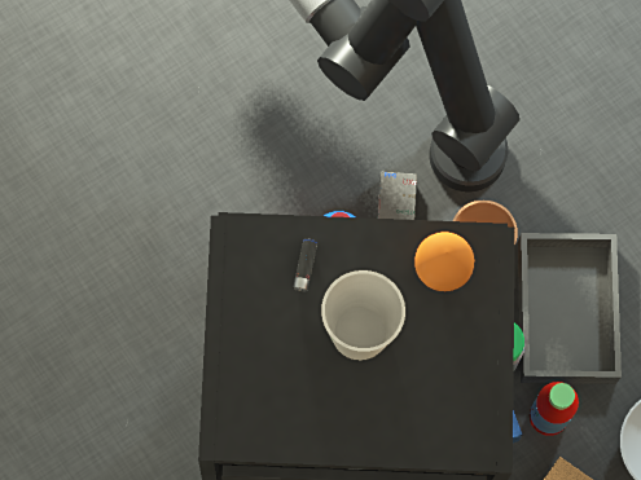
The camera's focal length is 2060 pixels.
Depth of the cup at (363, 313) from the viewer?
1.99 m

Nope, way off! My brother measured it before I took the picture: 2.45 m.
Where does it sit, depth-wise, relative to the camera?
2.45 m

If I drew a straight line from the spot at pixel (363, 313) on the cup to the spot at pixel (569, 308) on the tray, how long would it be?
0.91 m

